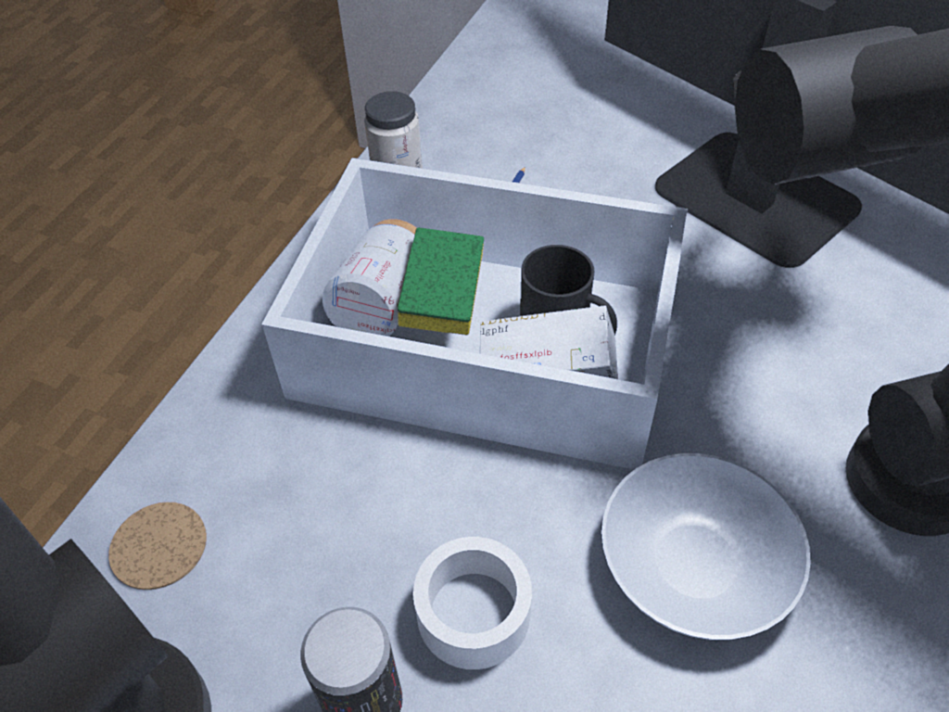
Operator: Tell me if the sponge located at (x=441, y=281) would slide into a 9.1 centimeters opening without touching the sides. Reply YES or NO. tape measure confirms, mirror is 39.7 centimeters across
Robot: YES.
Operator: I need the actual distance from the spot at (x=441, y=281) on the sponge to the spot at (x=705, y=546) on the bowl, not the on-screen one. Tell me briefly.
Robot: Looks like 36.2 centimeters.
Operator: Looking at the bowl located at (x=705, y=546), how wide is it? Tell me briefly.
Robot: 17.9 centimeters wide.
